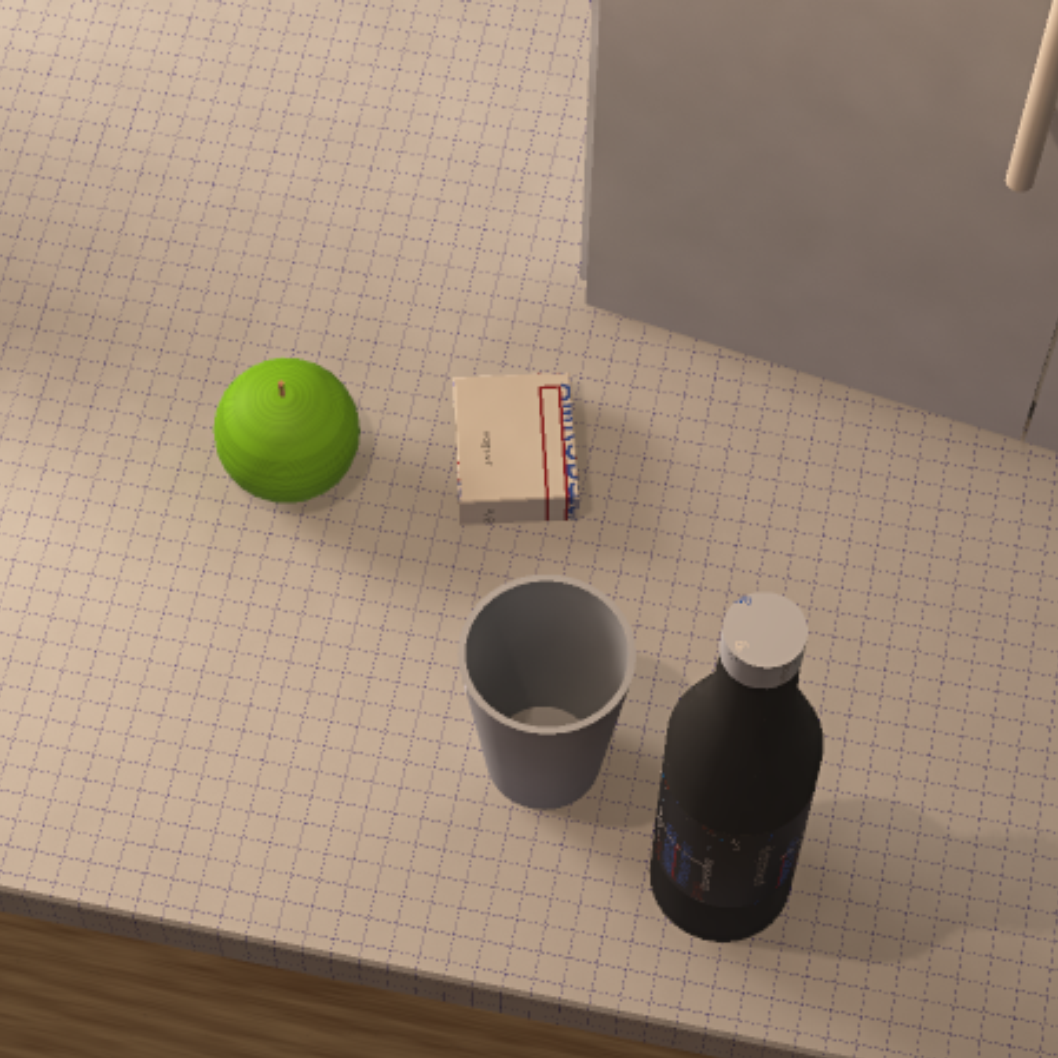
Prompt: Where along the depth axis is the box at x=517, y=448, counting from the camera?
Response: 1276 millimeters.

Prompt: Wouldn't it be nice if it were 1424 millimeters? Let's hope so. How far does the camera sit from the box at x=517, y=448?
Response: 1276 millimeters.

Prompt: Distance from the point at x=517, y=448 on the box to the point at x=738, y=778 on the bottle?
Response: 271 millimeters.

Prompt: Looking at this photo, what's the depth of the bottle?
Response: 1050 millimeters.

